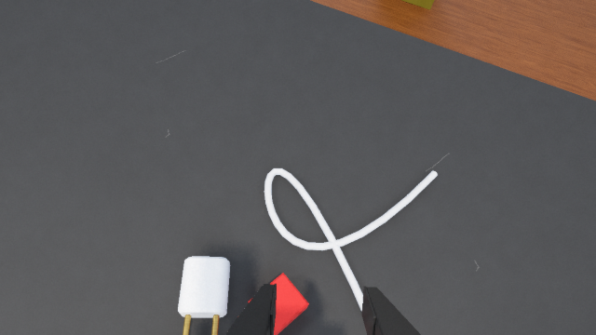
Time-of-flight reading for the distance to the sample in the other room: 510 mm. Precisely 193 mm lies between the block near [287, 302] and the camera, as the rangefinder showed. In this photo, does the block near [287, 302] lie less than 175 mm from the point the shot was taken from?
No
